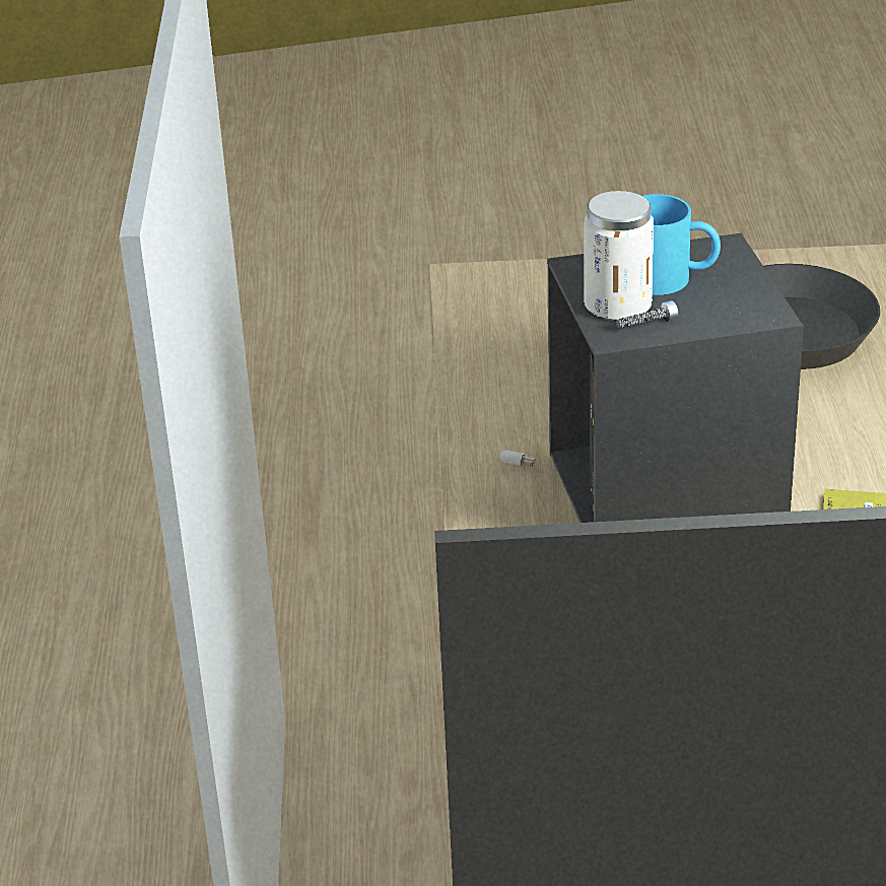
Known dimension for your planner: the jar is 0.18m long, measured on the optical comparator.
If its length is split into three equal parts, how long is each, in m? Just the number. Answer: 0.06
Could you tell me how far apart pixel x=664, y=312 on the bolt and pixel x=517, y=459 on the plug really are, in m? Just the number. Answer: 0.45
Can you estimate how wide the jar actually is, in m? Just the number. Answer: 0.09
